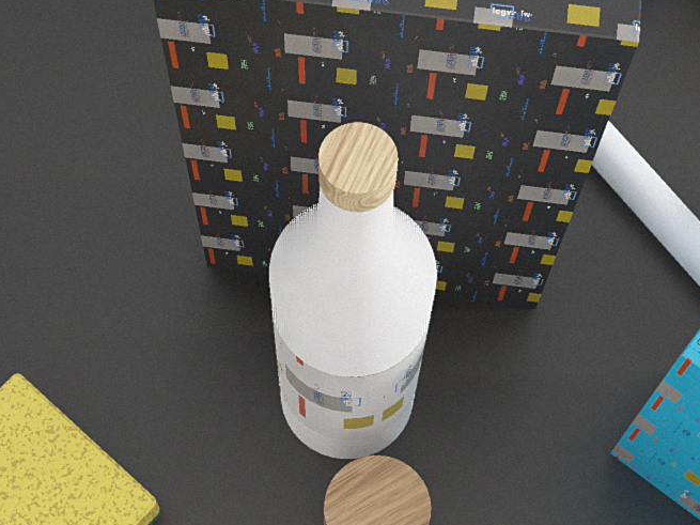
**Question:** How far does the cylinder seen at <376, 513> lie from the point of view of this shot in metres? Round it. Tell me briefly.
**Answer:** 0.73 metres.

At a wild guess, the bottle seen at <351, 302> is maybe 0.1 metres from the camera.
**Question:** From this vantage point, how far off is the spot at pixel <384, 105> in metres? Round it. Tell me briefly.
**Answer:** About 0.63 metres from the camera.

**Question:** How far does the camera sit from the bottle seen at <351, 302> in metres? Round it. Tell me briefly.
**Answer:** That's 0.6 metres.

